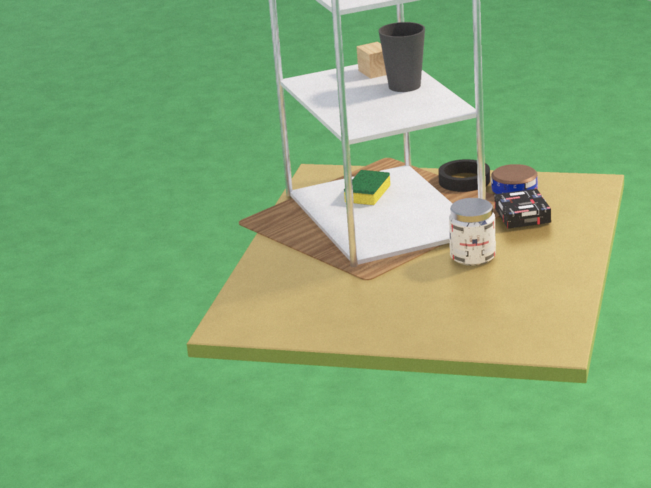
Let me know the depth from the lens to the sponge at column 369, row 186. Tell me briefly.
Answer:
Its depth is about 2.89 metres.
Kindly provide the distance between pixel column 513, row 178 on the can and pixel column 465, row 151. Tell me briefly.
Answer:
Estimated: 2.25 metres.
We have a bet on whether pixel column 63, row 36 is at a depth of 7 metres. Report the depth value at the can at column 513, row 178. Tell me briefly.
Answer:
Roughly 2.88 metres.
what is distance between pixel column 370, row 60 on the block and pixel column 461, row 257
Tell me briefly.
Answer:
Approximately 0.42 metres.
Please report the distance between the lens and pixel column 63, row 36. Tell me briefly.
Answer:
Maybe 6.49 metres.
